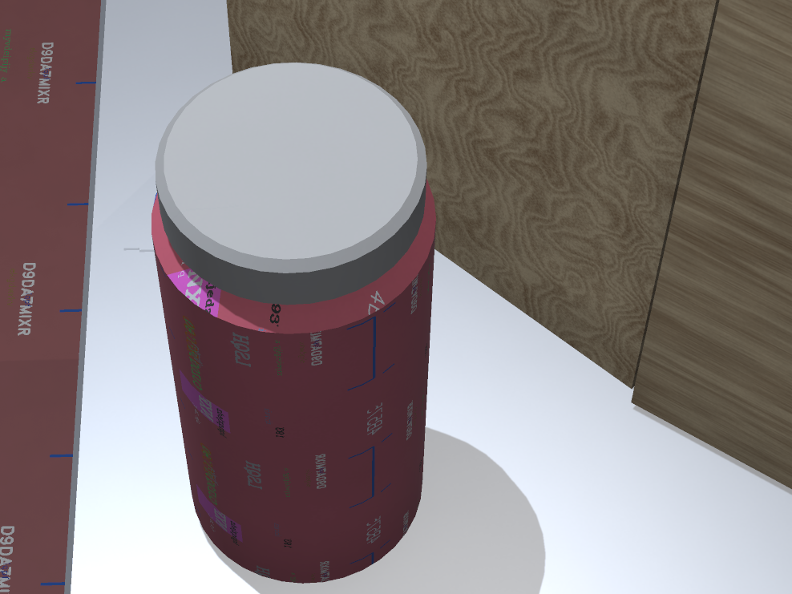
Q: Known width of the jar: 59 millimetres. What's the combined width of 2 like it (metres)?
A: 0.118 m
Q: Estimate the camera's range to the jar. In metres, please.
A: 0.39 m
